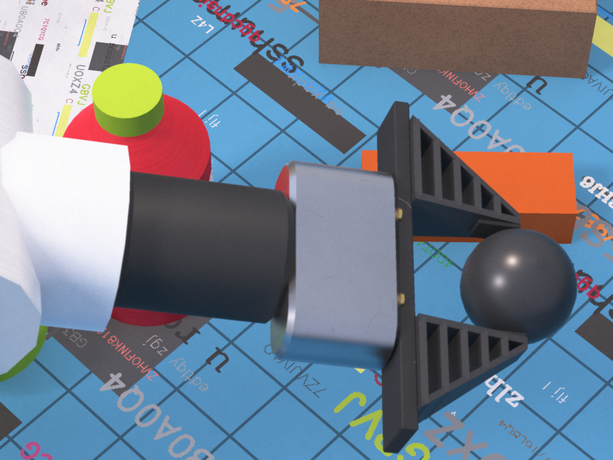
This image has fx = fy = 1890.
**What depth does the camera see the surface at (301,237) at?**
~66.2 cm

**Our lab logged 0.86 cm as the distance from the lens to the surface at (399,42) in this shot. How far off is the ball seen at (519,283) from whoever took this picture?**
~67.2 cm

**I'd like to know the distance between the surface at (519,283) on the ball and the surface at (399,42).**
~31.9 cm

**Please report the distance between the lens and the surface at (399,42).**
That 0.86 cm doesn't fit this picture. I'd estimate 96.9 cm.

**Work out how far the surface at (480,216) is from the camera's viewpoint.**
~69.5 cm

